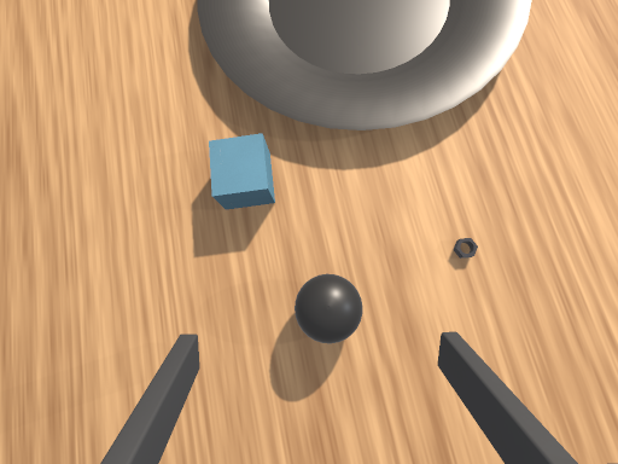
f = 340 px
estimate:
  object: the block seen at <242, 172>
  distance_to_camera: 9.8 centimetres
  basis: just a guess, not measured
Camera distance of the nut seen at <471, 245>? ~17.8 centimetres
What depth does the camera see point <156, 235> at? ~19.2 centimetres
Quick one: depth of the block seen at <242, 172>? ~17.2 centimetres
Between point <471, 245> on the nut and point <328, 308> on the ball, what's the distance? ~8.7 centimetres
